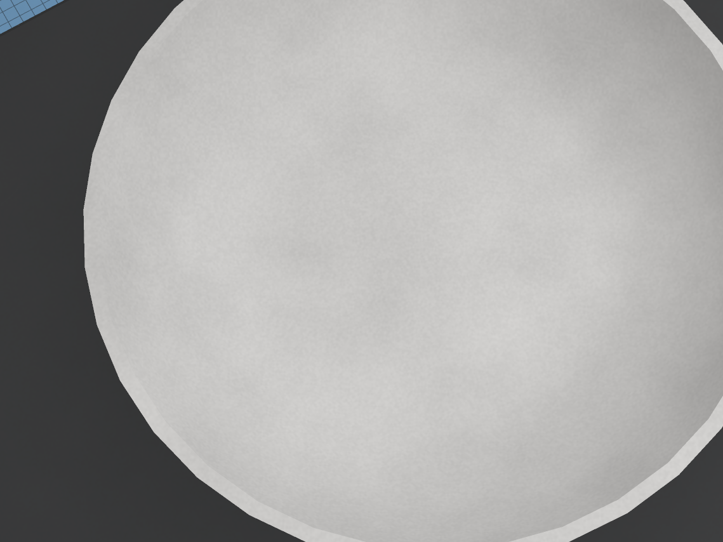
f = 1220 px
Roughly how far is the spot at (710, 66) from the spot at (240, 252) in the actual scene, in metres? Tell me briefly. It's about 0.109 m.
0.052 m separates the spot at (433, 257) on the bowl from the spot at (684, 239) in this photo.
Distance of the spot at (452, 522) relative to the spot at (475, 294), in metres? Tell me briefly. Straight line: 0.051 m.
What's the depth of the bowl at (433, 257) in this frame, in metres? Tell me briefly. 0.259 m from the camera.
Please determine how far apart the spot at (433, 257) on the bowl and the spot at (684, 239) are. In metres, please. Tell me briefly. From what you told me, 0.052 m.
